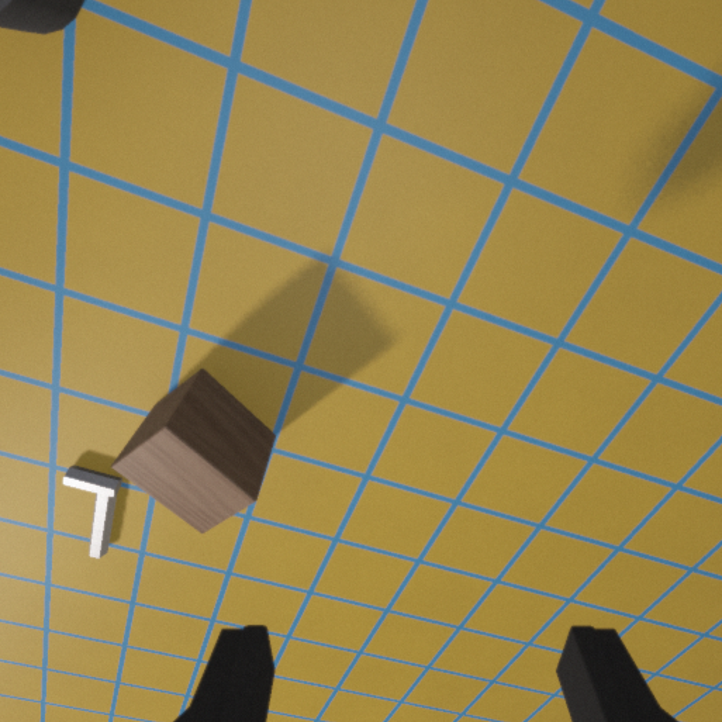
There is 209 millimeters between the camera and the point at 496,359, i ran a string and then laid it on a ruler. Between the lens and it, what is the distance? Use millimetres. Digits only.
209
